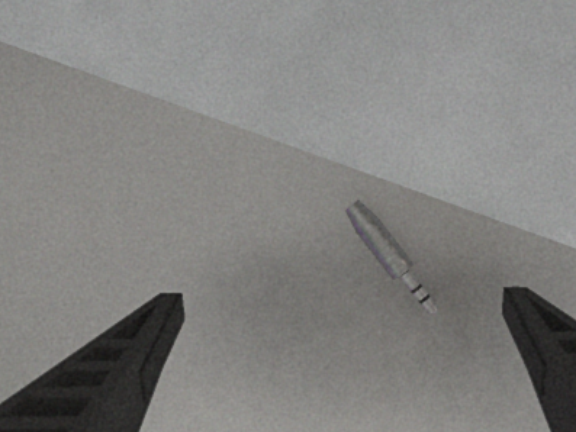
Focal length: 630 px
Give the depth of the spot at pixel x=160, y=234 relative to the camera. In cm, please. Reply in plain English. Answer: The spot at pixel x=160, y=234 sits about 19.1cm away.
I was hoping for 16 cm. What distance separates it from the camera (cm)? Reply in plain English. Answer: It's 19.1cm away.
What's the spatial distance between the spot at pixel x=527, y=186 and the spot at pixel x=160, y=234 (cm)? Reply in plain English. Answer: Roughly 10.8cm in a straight line.
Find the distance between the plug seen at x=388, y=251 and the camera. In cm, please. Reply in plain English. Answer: About 17.2cm from the camera.
